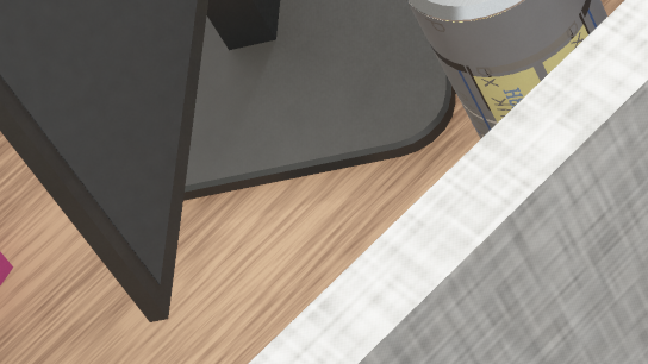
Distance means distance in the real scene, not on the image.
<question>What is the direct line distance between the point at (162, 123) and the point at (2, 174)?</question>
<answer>They're about 227mm apart.</answer>
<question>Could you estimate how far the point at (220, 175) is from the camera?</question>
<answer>I'd estimate 1059mm.</answer>
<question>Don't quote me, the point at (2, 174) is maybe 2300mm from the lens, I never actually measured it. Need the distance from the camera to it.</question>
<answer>I'd say 1132mm.</answer>
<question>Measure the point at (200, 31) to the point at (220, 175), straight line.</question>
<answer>It comes to 97mm.</answer>
